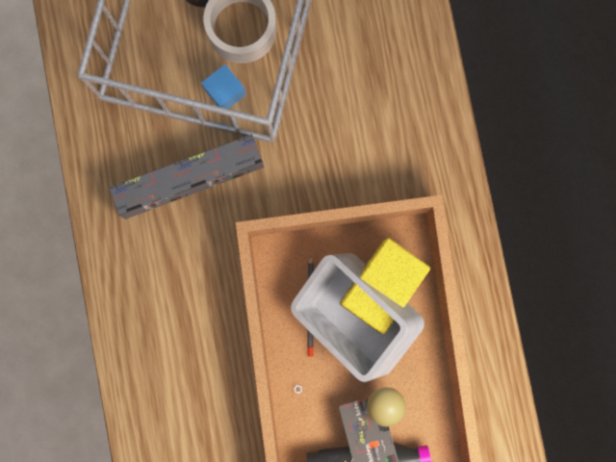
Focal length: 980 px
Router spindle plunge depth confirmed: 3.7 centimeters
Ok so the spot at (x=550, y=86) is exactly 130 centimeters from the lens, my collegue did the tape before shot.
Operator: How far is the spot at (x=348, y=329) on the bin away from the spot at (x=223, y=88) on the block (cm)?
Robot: Approximately 33.1 centimeters.
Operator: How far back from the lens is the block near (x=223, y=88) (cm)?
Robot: Approximately 119.2 centimeters.
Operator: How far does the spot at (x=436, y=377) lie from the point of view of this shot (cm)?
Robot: Approximately 119.5 centimeters.
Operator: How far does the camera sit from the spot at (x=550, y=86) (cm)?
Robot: 130 centimeters.
